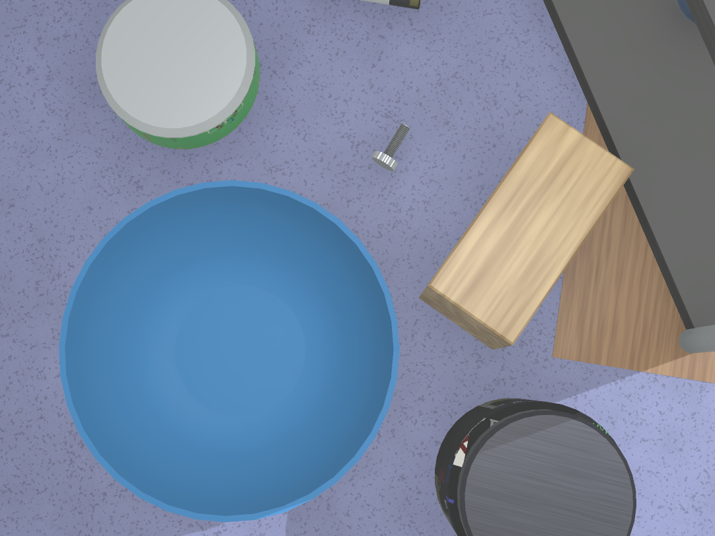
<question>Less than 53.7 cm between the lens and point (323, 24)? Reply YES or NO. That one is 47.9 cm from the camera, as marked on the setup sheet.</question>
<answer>YES</answer>
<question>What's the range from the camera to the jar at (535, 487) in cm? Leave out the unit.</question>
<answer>36.5</answer>
